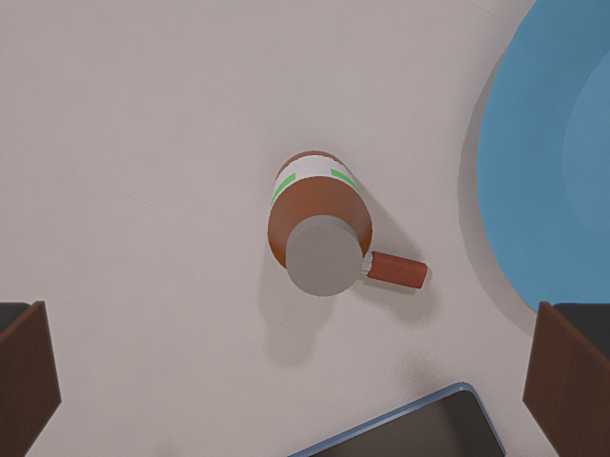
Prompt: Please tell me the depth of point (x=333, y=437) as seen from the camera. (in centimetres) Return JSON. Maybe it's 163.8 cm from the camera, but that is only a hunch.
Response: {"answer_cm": 35.7}

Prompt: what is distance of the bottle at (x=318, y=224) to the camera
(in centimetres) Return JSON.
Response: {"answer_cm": 19.3}

